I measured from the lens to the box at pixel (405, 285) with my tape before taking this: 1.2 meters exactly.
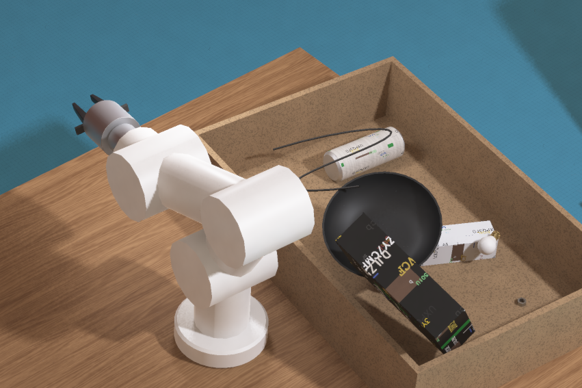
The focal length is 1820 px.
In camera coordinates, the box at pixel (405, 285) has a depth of 1.2 meters.
